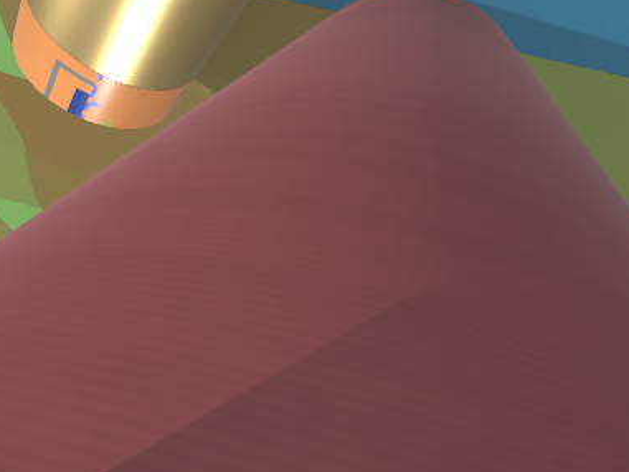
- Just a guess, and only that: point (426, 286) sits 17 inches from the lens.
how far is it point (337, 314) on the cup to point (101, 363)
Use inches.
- About 0.3 inches apart.
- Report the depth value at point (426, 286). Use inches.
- About 0.6 inches from the camera.
